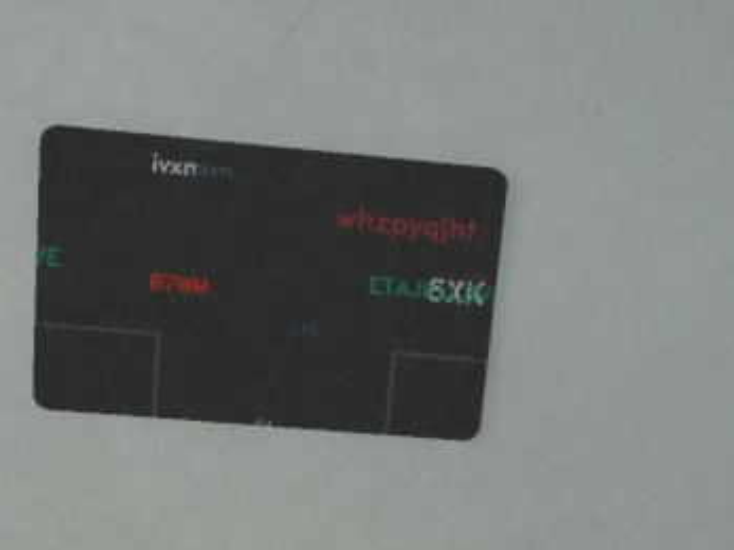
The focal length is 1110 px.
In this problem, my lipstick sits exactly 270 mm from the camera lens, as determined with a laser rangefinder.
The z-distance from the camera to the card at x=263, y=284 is 212 mm.
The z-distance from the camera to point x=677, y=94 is 206 mm.
